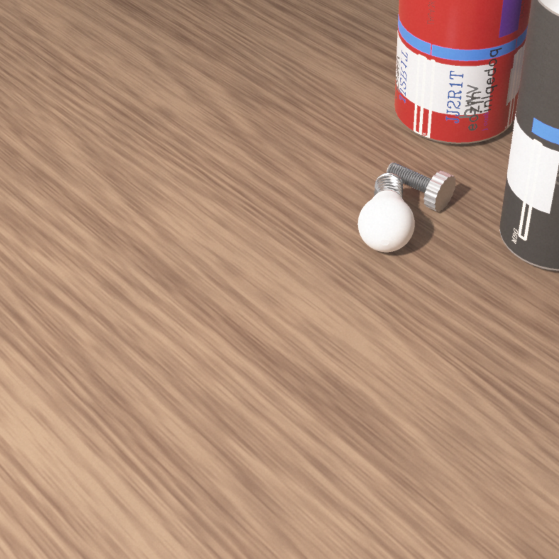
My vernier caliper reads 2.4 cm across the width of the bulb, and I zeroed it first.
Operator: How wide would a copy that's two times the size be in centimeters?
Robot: 4.8 cm
